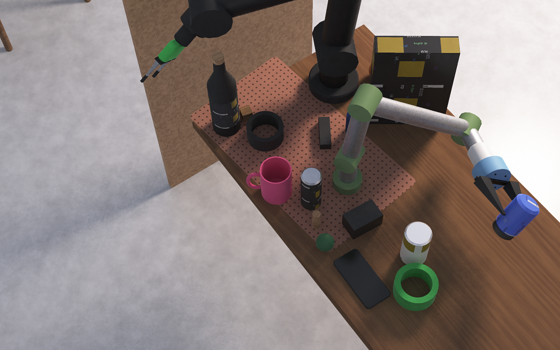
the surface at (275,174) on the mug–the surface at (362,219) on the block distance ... 0.27 meters.
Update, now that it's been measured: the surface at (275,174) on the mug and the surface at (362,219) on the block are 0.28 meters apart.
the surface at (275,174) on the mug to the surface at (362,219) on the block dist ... 0.28 meters.
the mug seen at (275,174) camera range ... 2.45 meters.
